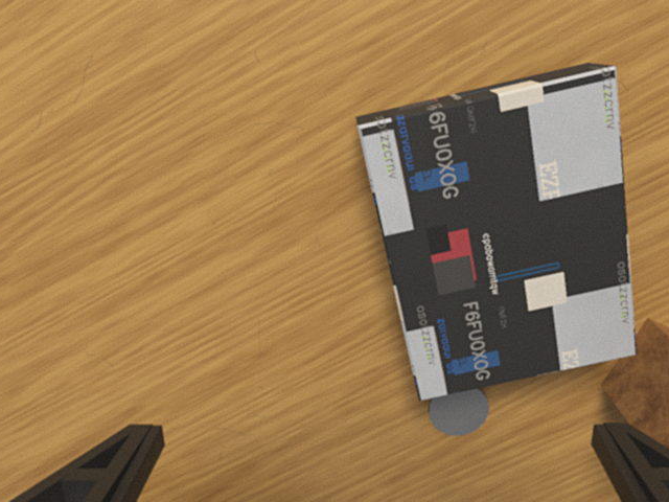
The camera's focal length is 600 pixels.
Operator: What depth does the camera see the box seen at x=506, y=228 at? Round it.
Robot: 0.19 m
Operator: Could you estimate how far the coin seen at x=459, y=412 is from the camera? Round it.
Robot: 0.23 m
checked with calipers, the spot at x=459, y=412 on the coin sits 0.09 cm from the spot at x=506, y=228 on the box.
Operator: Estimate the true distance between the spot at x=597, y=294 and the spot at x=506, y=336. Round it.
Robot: 0.03 m
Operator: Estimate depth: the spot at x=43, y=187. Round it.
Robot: 0.21 m
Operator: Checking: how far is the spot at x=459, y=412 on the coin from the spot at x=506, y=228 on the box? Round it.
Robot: I think there's been a mix-up: it looks like 0.09 m, not 0.09 cm.
